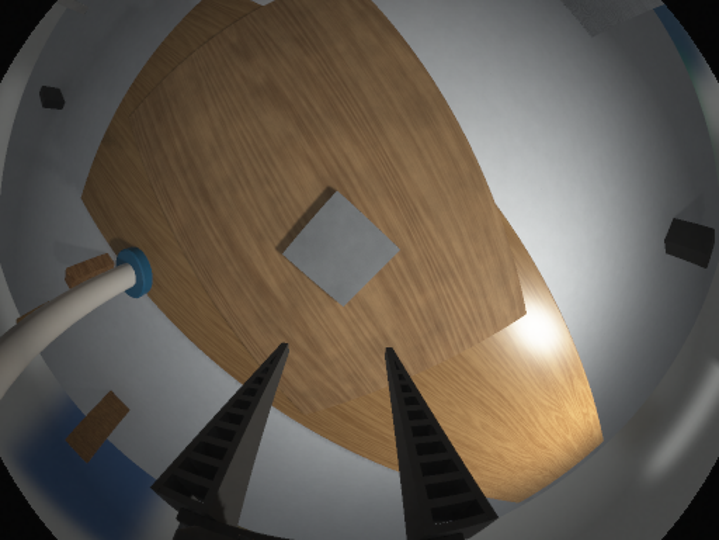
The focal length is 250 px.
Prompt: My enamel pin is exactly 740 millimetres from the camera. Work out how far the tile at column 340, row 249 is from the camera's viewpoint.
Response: approx. 309 millimetres

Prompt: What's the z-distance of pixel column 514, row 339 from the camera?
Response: approx. 361 millimetres

